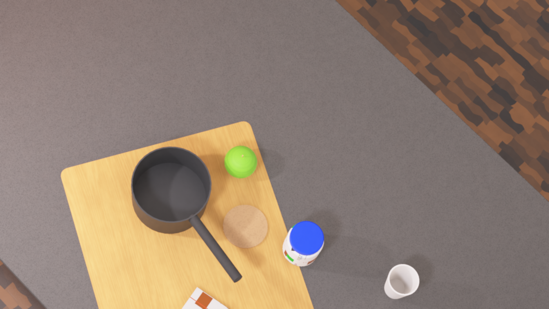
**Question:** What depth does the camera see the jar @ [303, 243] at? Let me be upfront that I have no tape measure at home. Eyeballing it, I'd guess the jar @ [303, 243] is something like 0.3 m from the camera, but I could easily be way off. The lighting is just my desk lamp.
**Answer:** The camera sees the jar @ [303, 243] at a depth of 2.38 m.

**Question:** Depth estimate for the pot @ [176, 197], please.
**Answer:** The depth of the pot @ [176, 197] is 2.48 m.

